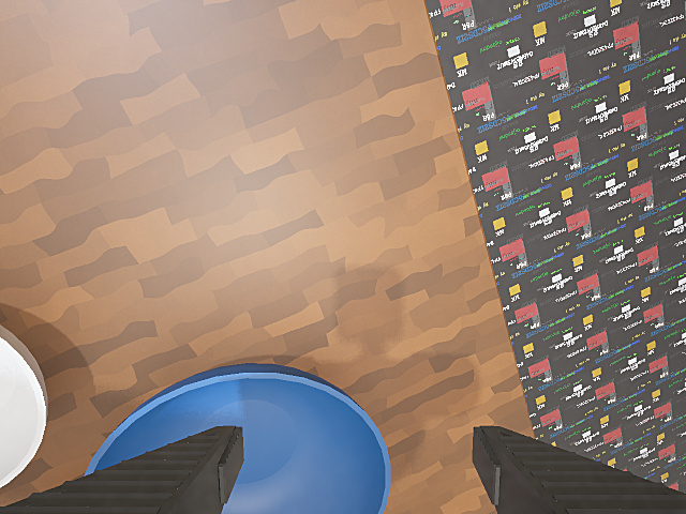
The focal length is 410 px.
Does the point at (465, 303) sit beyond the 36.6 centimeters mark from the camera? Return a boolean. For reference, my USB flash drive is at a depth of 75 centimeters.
False
